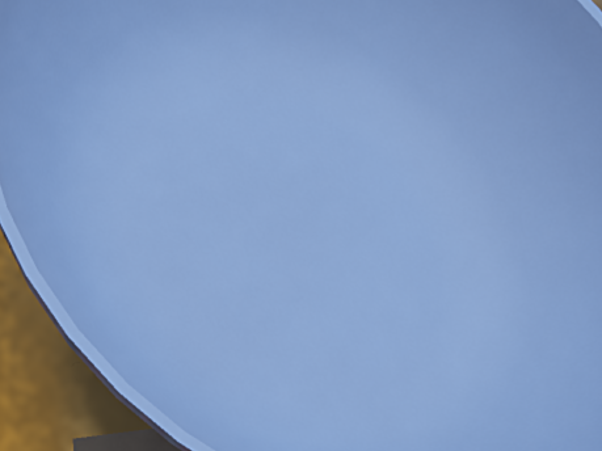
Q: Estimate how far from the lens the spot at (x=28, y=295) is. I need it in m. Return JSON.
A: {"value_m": 1.156}
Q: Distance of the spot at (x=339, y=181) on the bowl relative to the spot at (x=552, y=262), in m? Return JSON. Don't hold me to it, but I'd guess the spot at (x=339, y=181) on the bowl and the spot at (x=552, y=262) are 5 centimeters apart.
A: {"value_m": 0.048}
